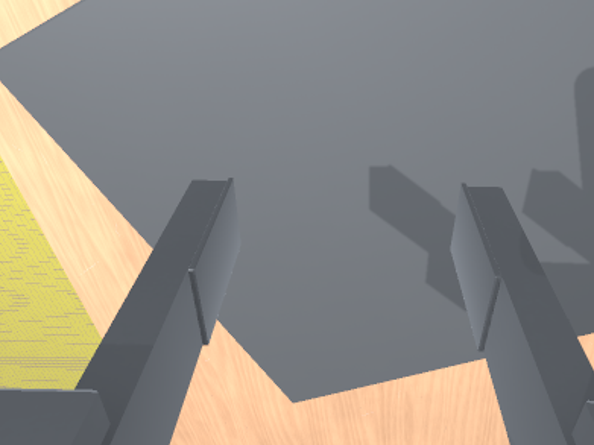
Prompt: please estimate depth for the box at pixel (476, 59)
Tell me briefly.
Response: Its depth is about 5.7 in.

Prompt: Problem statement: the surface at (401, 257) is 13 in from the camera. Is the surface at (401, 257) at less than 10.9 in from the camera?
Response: no

